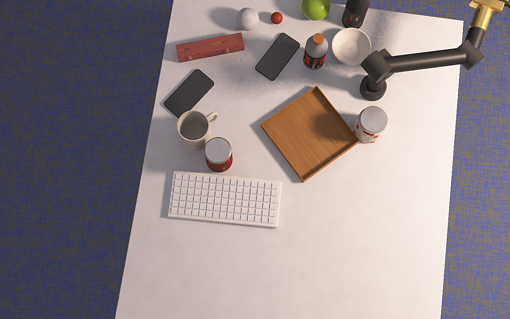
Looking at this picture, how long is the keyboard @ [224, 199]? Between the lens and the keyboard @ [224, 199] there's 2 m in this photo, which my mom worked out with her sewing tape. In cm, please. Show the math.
Distance from the camera = 200.0 cm, as given
Edges: (170, 193), (279, 204)
Size in the image = sqrt((279 - 170)^2 + (204 - 193)^2) = 110 px
Focal length ≈ 710 px
Actual size = distance from the camera * size in the image / focal length = 200.0 * 110 / 710 = 31.0 cm
